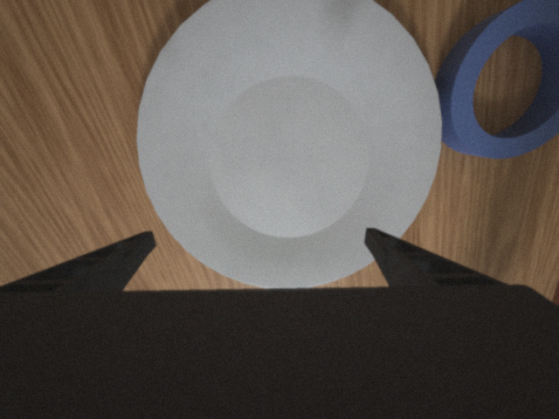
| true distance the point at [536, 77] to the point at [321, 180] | 196 millimeters |
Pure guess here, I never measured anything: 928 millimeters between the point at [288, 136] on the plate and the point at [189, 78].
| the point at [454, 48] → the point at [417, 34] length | 31 millimeters |
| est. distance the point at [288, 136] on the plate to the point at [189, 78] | 87 millimeters |
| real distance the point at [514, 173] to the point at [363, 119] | 165 millimeters |
